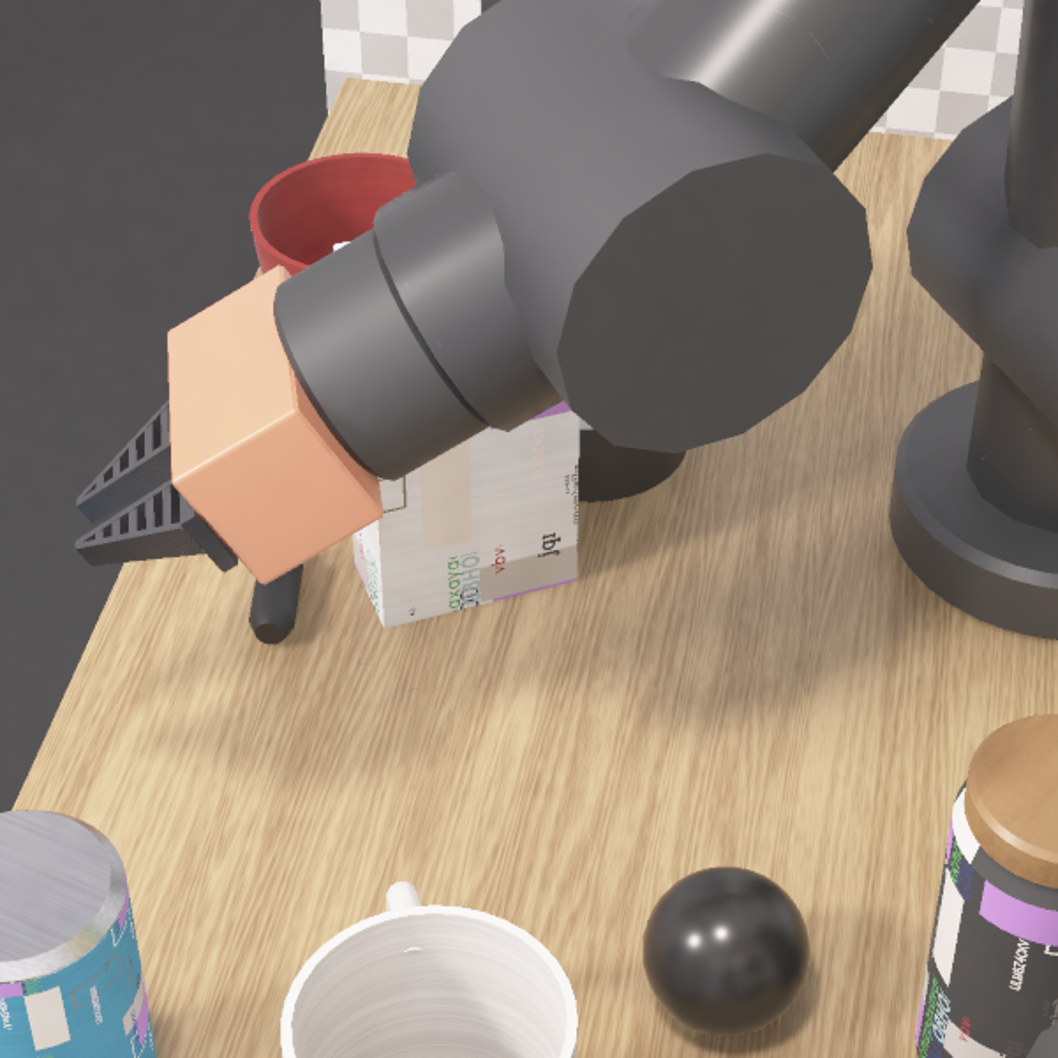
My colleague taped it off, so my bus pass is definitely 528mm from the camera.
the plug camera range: 973mm
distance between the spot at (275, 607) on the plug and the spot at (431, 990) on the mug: 239mm
